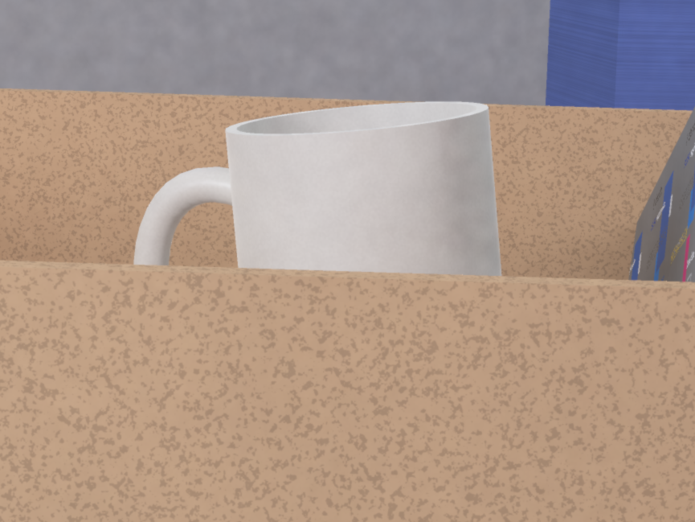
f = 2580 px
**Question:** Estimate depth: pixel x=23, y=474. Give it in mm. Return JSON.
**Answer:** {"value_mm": 502}

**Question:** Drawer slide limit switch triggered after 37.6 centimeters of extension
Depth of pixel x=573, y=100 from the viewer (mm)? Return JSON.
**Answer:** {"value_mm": 2134}

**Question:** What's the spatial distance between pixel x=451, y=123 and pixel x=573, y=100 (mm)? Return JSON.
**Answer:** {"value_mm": 1483}

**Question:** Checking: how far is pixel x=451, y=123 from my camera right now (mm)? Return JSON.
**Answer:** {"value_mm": 663}

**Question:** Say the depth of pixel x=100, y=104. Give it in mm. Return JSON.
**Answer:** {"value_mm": 884}

